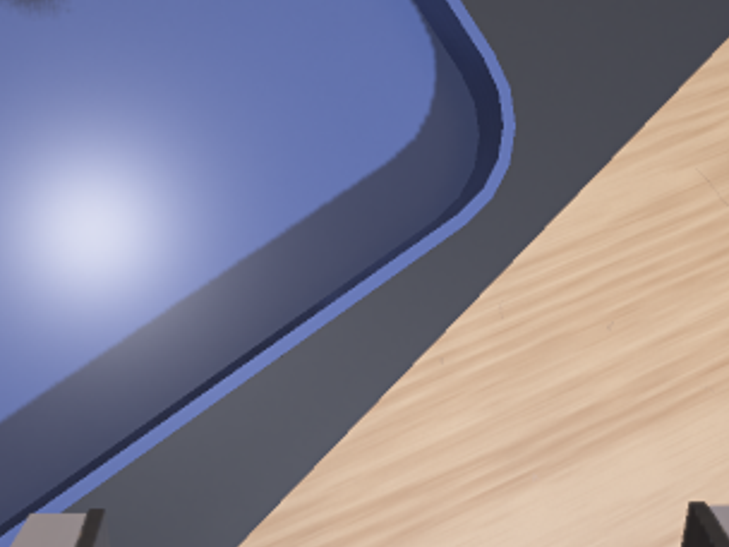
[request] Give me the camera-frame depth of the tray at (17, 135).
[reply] 20 cm
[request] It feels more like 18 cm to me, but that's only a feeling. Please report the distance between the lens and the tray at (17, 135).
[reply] 20 cm
